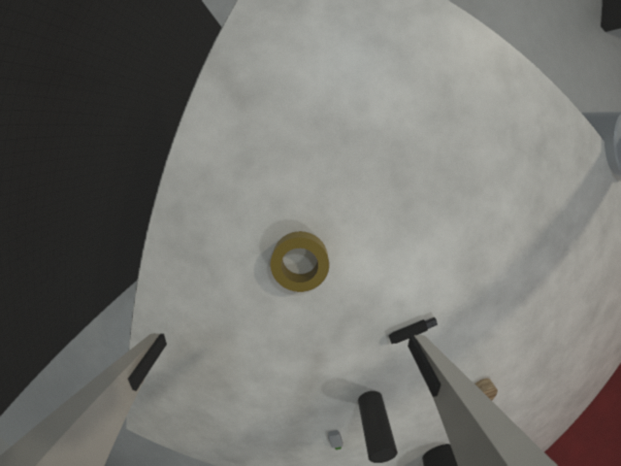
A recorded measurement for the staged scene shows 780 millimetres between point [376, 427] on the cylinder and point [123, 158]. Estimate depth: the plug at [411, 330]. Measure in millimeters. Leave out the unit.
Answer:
372
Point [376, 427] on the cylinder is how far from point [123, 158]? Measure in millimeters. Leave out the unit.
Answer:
780
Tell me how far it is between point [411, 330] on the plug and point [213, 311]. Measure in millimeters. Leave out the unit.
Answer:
271
